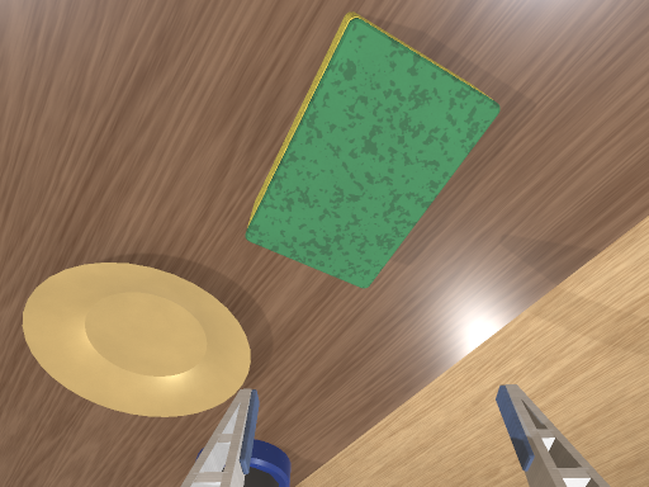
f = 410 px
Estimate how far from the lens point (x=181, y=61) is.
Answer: 19.6 centimetres
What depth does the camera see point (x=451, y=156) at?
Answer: 18.3 centimetres
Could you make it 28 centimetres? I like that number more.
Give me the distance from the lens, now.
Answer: 18.3 centimetres
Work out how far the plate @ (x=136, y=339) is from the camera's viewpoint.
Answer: 29.2 centimetres
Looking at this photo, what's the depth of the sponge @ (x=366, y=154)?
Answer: 18.3 centimetres
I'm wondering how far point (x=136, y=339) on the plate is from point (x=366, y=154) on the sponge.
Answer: 21.7 centimetres
